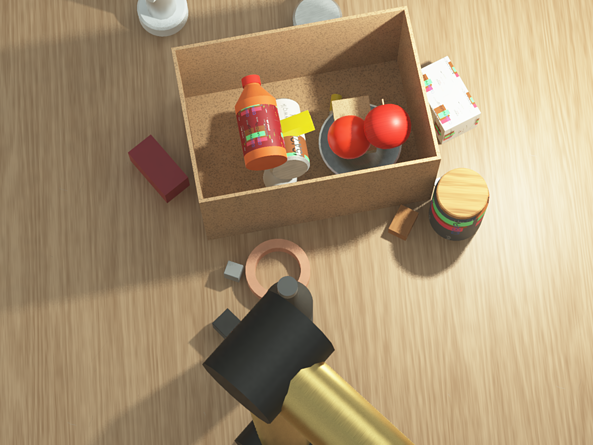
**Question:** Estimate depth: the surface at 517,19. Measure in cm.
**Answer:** 280 cm.

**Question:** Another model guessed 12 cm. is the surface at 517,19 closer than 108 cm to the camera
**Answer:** Nope.

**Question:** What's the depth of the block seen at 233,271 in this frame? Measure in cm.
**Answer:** 265 cm.

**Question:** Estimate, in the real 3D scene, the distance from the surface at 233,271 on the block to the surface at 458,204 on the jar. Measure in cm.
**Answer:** 39 cm.

